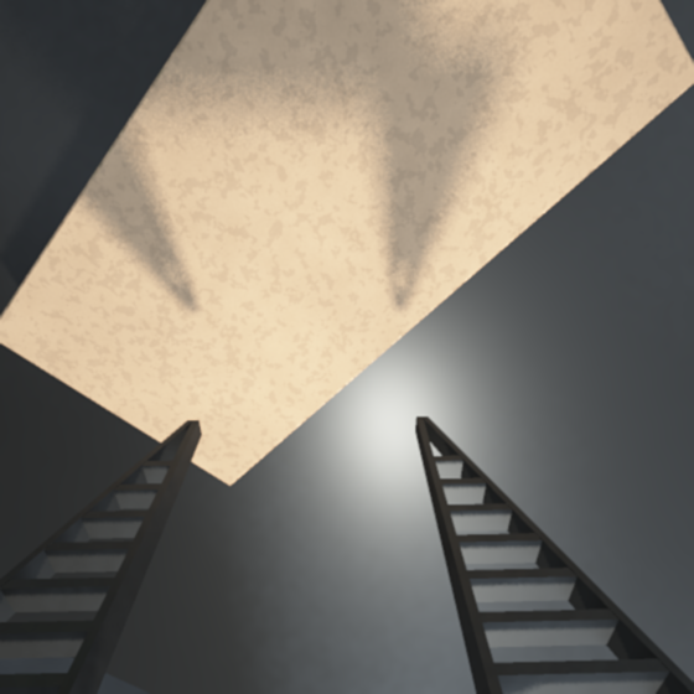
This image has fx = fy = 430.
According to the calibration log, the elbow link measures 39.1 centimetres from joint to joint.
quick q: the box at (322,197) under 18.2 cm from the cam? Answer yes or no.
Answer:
yes
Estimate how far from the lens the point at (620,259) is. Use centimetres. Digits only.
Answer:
16.2
